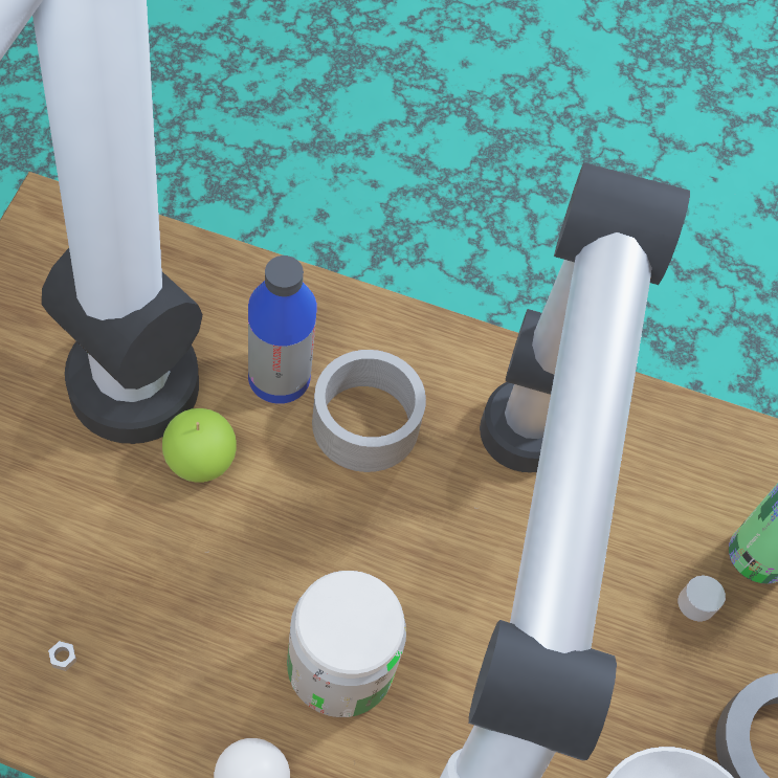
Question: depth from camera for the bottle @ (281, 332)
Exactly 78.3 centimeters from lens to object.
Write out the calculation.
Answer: Depth = 78.3 cm (as stated)
Answer: 78.3 cm
